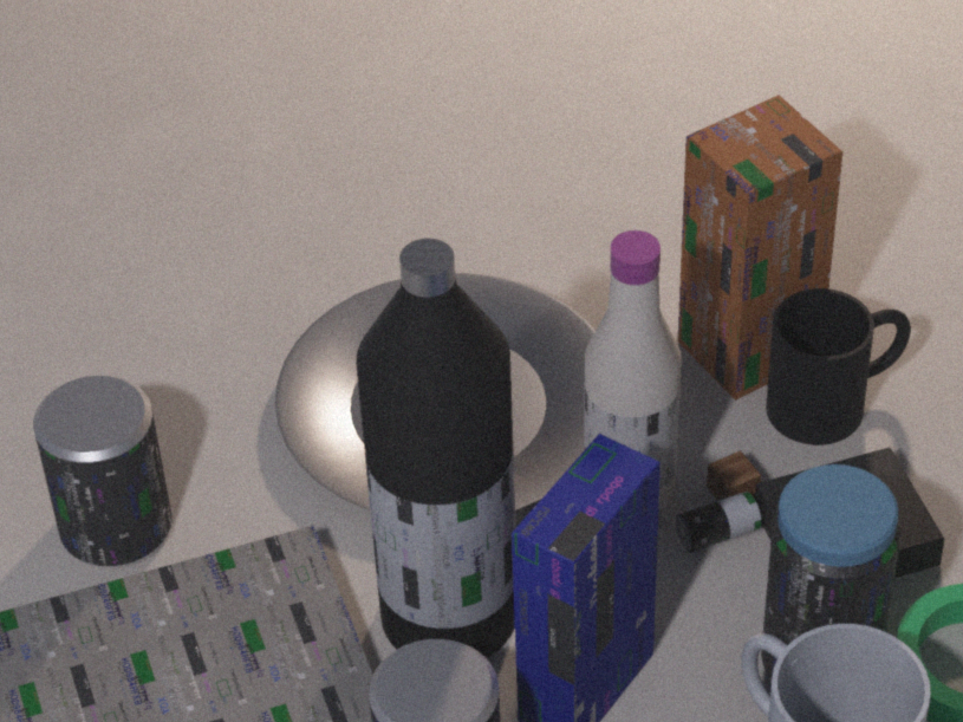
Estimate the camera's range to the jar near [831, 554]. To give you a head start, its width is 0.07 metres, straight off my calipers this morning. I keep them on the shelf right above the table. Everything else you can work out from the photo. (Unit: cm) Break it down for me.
True span ≈ 7.0 cm (your figure)
Endpoints: (771, 550), (895, 561)
Span in the image = √((895 - 771)² + (561 - 550)²) = 124 px
Focal length ≈ 2480 px
Distance = focal length · true span / span in the image = 2480 · 7.0 / 124 = 140.0 cm
